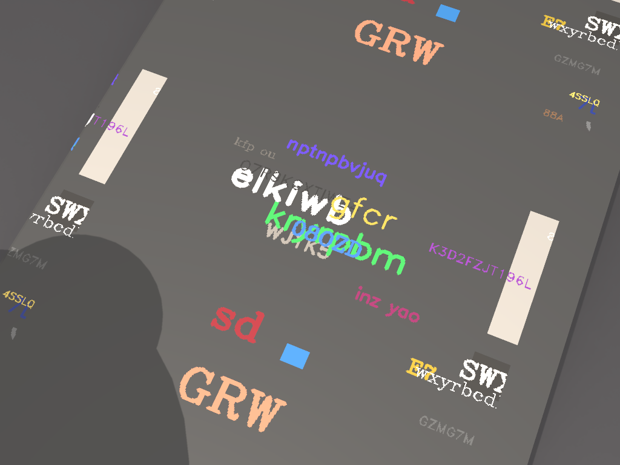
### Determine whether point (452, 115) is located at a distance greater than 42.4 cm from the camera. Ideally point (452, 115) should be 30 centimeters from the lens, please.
no

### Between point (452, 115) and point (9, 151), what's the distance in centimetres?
approximately 13 cm

